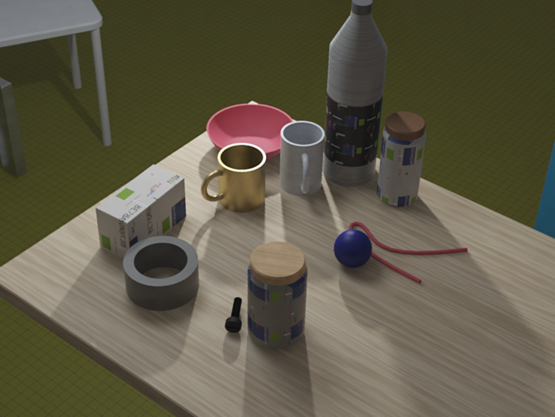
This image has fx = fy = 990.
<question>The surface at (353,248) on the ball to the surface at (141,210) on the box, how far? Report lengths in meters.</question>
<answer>roughly 0.31 metres</answer>
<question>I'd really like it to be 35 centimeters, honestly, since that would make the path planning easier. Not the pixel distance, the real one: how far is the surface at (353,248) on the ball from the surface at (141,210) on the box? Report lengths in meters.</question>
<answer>Around 0.31 metres.</answer>
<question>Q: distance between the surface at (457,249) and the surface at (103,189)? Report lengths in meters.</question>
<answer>Looks like 1.81 metres.</answer>
